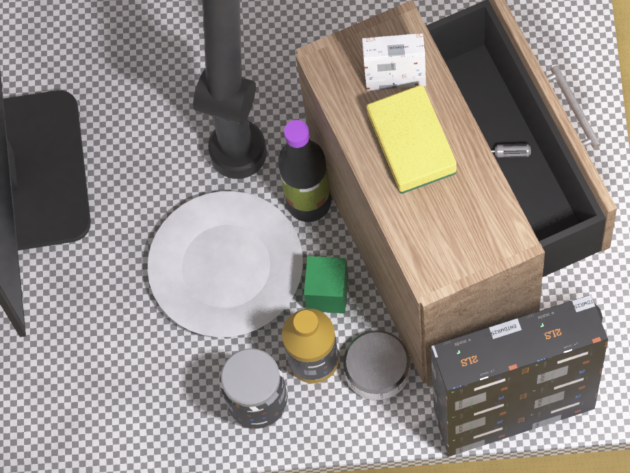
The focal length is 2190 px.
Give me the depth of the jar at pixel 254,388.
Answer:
2.7 metres or so.
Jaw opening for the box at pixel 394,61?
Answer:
About 0.07 metres.
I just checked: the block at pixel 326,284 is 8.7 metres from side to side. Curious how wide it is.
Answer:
I think there's been a mix-up: it looks like 0.05 metres, not 8.7 metres.
